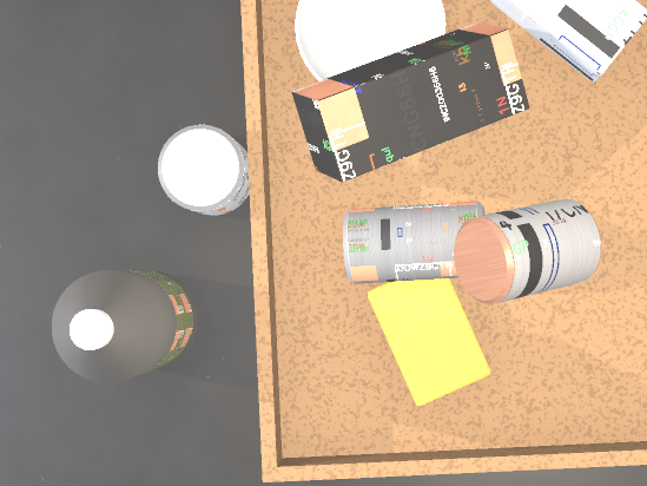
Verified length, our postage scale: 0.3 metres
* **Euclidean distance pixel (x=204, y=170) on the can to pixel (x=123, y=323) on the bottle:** 0.2 metres
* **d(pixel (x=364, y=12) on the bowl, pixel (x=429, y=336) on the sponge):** 0.3 metres
